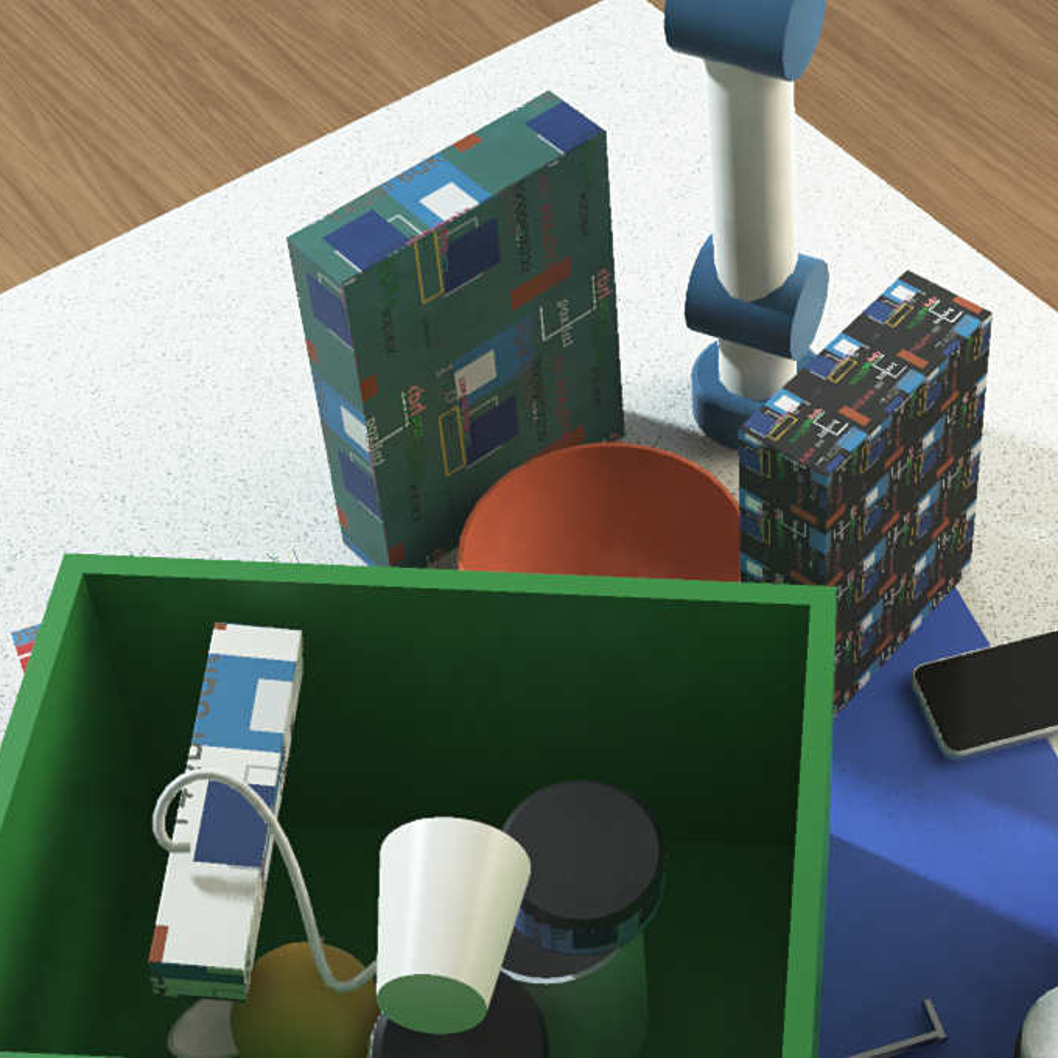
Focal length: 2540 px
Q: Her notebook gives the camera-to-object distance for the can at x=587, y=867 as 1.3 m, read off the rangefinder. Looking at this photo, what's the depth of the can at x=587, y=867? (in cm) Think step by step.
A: Distance from the camera = 130.0 cm, as given
There's nothing to calculate: the depth is 130.0 cm.
